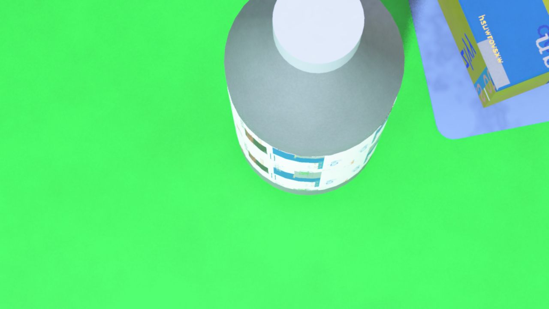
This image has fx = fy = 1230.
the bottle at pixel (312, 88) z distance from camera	425 millimeters
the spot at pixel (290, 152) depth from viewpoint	465 millimeters
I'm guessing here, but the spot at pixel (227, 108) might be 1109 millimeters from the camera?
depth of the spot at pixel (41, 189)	572 millimeters
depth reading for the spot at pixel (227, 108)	578 millimeters
